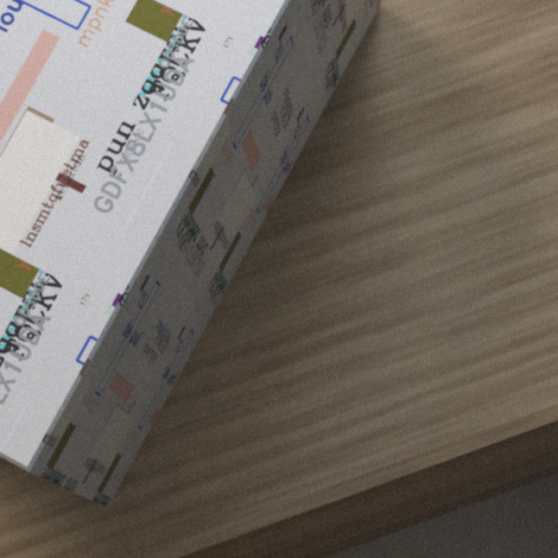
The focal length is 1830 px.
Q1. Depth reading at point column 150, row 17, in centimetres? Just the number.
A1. 40.1

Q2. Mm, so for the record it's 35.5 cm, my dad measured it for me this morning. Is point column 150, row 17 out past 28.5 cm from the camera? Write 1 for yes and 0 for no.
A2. 1

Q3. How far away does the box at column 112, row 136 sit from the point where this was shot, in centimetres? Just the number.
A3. 35.1

